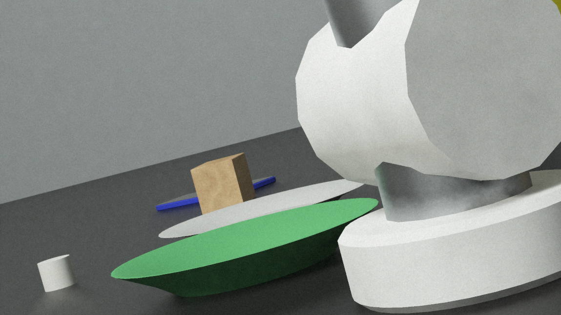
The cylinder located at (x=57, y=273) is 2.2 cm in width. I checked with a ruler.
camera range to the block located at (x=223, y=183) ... 91.2 cm
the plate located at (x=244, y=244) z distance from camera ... 59.5 cm
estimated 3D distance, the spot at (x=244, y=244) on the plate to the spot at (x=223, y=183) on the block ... 32.4 cm
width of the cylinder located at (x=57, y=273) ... 2.2 cm
